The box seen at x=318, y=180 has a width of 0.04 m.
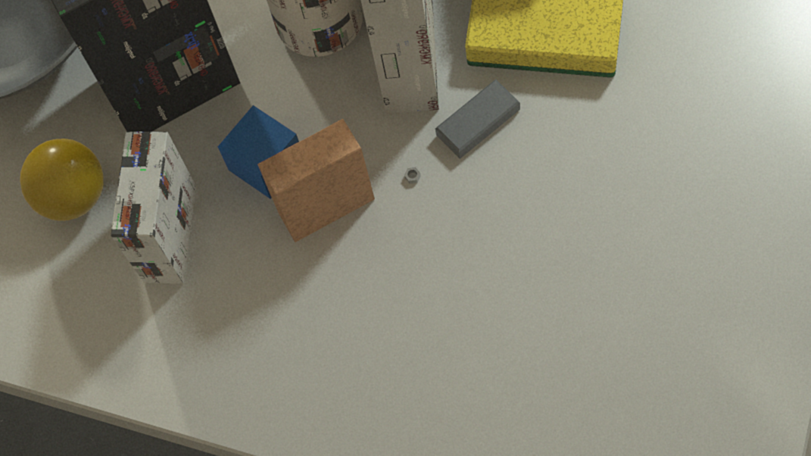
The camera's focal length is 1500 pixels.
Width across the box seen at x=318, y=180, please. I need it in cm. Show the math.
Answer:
True size = 4.0 cm (given)
So the width is 4.0 cm.
